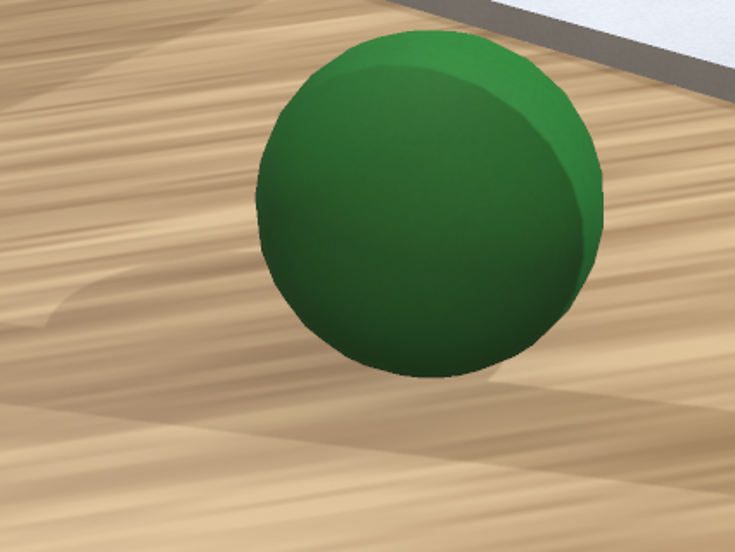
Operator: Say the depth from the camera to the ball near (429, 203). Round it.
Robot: 22 centimetres.
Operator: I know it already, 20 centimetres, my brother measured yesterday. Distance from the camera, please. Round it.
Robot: 20 centimetres.
